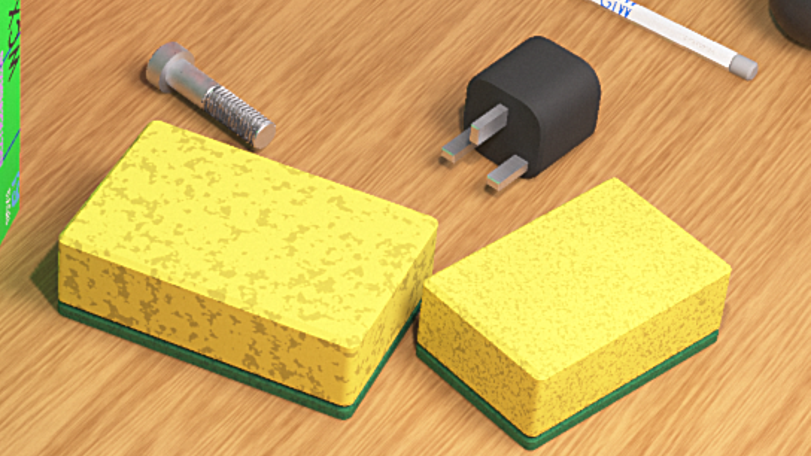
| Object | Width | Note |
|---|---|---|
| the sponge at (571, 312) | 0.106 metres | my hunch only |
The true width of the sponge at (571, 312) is 0.069 metres.
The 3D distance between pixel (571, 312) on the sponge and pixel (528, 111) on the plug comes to 0.11 metres.
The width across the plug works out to 0.053 metres.
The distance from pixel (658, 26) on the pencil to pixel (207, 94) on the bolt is 0.189 metres.
